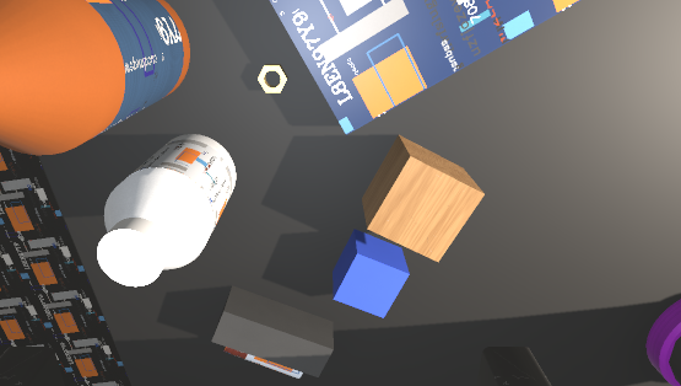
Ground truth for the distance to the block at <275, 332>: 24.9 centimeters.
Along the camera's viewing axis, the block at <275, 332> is 24.9 centimeters out.
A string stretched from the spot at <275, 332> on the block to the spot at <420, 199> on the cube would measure 10.5 centimeters.
